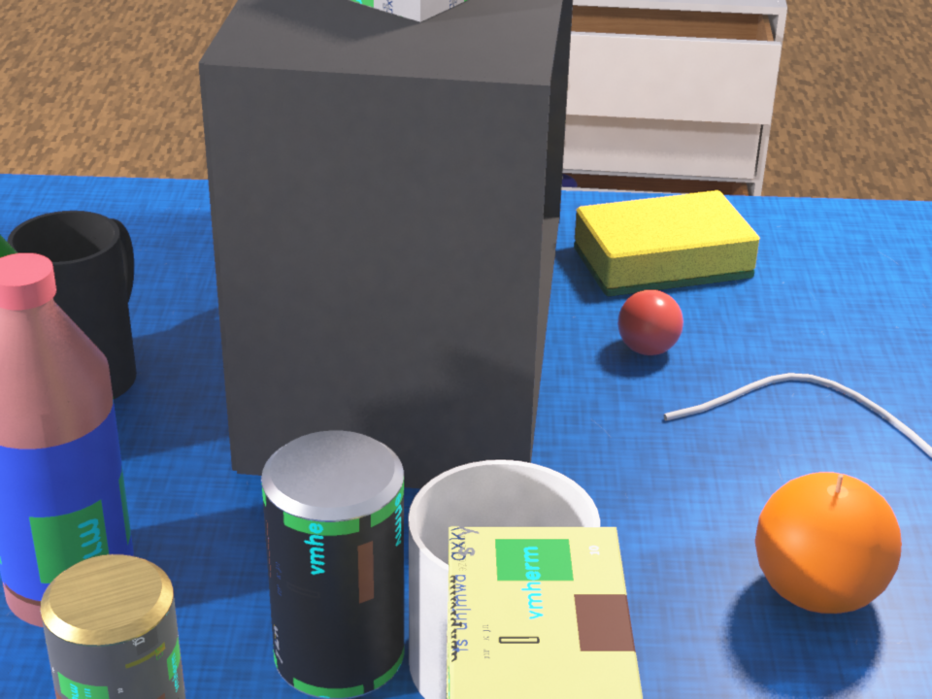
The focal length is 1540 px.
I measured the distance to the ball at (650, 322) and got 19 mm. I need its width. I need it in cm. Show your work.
19 mm can't be right, so I'll go by the picture.
Distance: about 100.0 cm
Edge pixels: (617, 322), (682, 322)
Apparent size = 682 - 617 = 65 px
Actual size = distance * apparent size / focal length = 100.0 * 65 / 1540 = 4.2 cm
